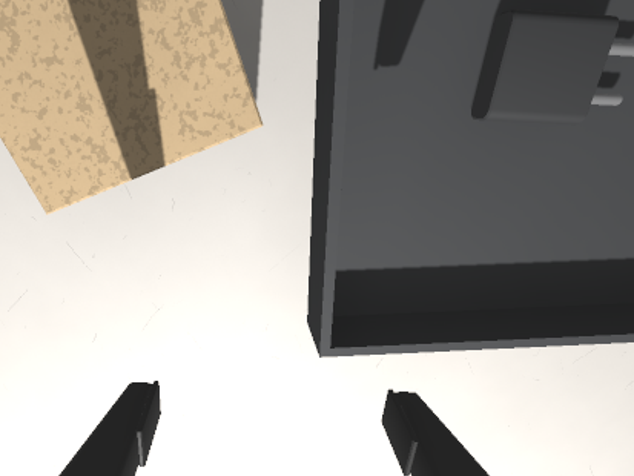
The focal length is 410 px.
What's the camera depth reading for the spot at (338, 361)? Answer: Somewhere near 242 mm.
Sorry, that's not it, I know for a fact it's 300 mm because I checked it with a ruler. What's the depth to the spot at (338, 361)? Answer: The camera is 300 mm from the spot at (338, 361).
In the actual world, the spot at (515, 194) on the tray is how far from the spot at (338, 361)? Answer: Straight line: 157 mm.
